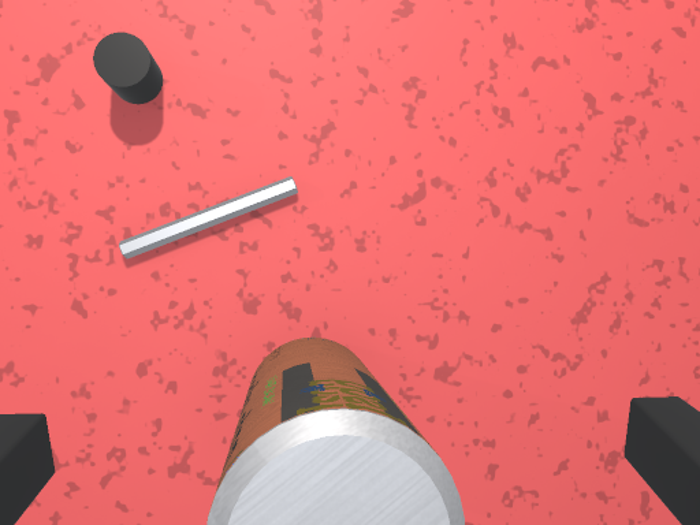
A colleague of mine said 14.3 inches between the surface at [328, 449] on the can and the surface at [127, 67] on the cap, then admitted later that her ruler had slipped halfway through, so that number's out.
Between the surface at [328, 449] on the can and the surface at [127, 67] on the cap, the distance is 6.8 inches.
